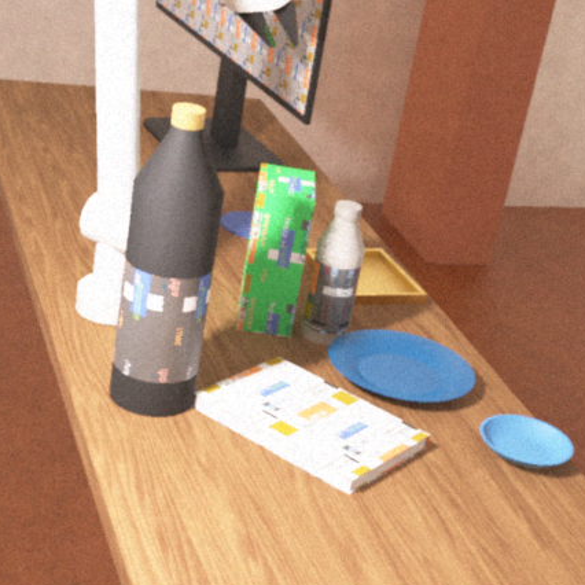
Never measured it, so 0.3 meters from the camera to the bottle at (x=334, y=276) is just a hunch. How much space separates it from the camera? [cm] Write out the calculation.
Physical span ≈ 17.2 cm
Edges: (321, 344), (350, 201)
Span in the image = √((350 − 321)² + (344 − 201)²) = 146 px
Focal length ≈ 1340 px
Distance = focal length × physical span ÷ span in the image = 1340 × 17.2 ÷ 146 = 157.9 cm
